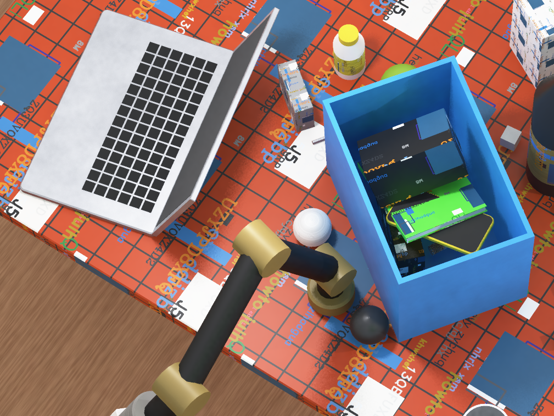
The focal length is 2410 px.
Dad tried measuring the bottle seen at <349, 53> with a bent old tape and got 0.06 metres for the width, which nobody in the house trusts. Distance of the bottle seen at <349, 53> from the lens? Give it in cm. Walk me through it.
Physical size ≈ 4.7 cm
Opposite edges: (333, 52), (364, 52)
Apparent size = 364 − 333 = 31 px
Distance from the camera = focal length × physical size ÷ apparent size = 2410 × 4.7 ÷ 31 = 365.4 cm
